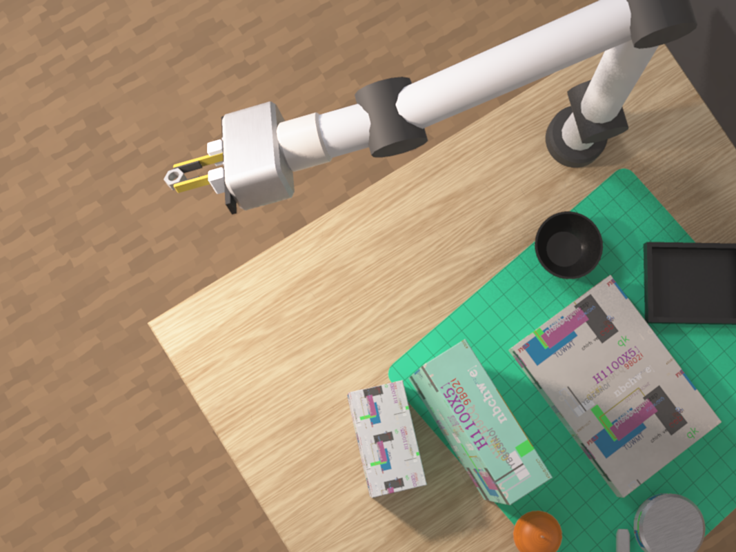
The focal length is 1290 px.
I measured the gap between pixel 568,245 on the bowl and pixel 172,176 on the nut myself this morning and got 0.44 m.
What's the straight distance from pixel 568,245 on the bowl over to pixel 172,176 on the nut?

0.44 m

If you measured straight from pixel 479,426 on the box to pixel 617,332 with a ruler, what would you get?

0.23 m

